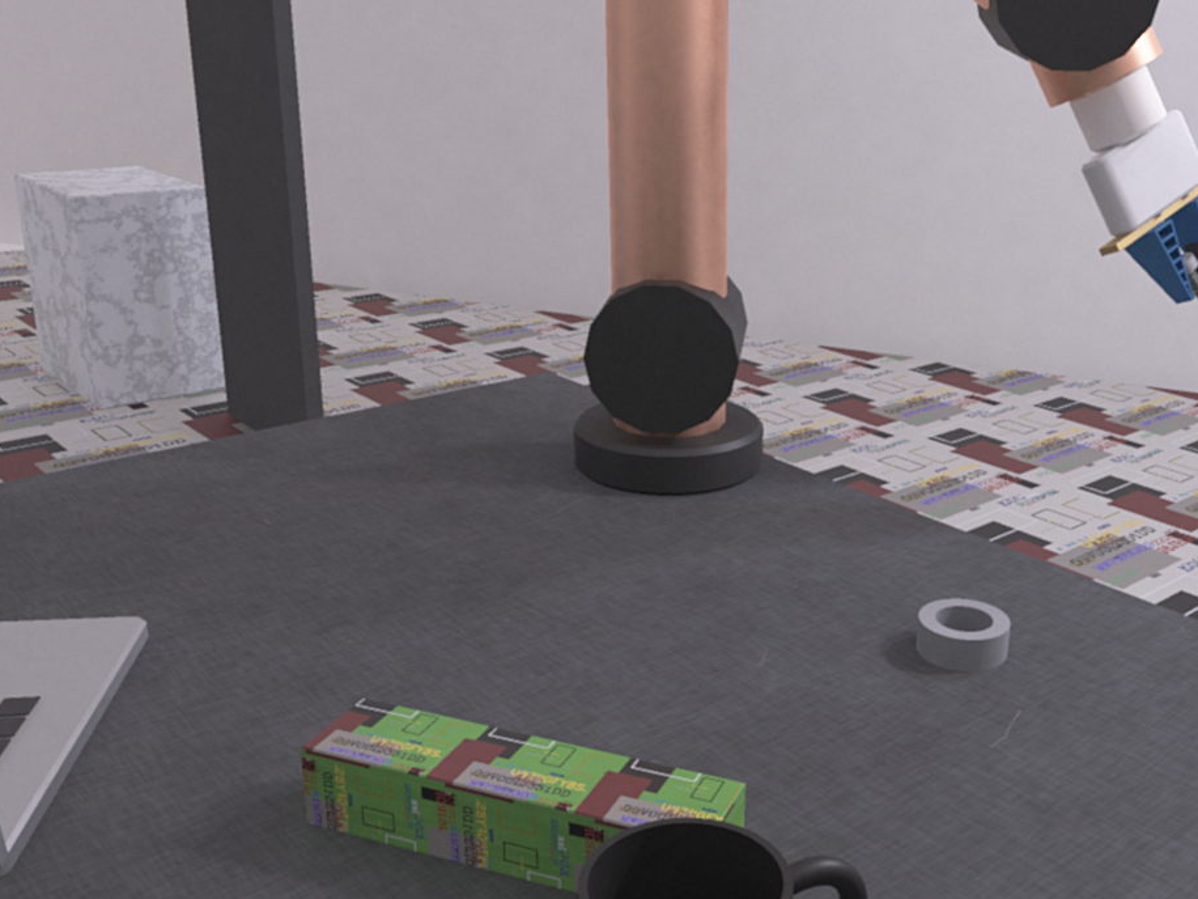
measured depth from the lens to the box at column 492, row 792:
53.5 cm
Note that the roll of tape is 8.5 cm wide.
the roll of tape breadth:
8.5 cm
